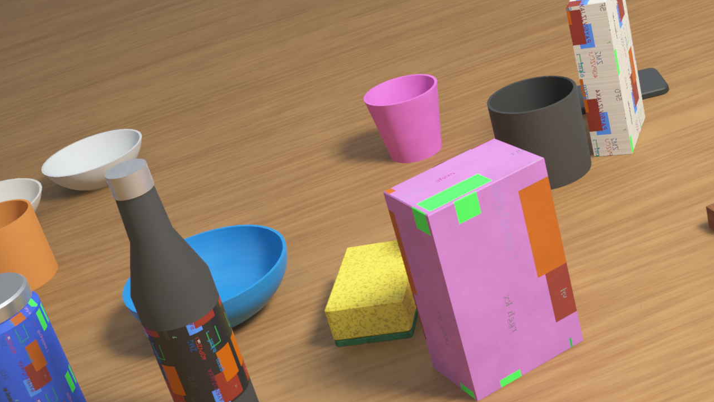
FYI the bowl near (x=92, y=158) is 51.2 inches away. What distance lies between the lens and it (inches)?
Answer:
51.2
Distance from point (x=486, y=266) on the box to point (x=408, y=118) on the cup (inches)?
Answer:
15.1
